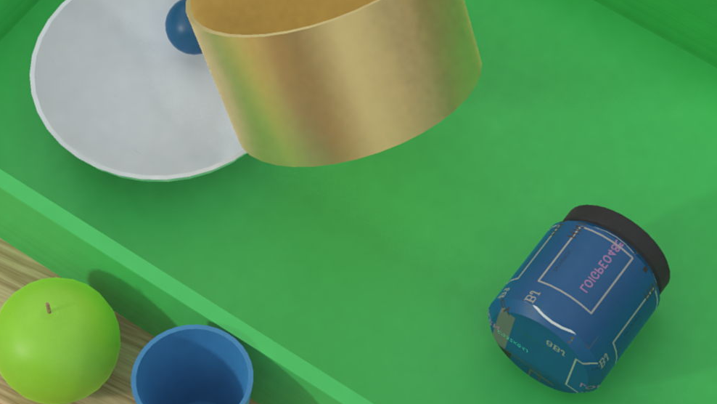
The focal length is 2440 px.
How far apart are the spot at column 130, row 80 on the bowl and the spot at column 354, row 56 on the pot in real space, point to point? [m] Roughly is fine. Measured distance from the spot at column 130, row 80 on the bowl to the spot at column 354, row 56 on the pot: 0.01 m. It looks closer to 0.3 m, so I'd double-check that 0.01 m.
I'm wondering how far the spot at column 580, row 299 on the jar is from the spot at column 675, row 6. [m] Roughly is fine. 0.3 m
